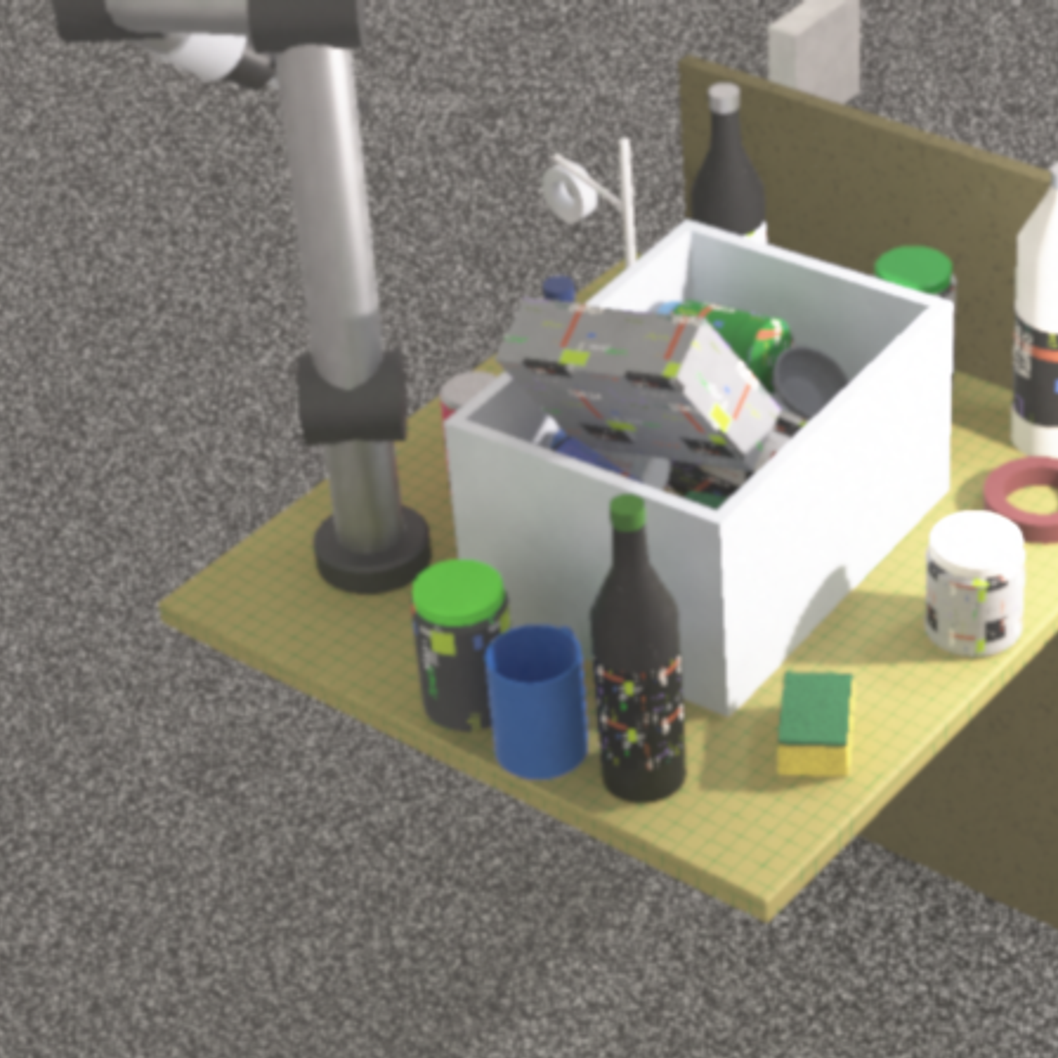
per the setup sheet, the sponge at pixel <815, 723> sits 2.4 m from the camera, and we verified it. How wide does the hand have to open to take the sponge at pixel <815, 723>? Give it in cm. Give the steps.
Distance ≈ 240.0 cm (given)
Opposite edges: (781, 721), (851, 725)
Apparent span = √((851 - 781)² + (725 - 721)²) = 70 px
Focal length ≈ 3000 px
Real span = distance × apparent span / focal length = 240.0 × 70 / 3000 = 5.6 cm
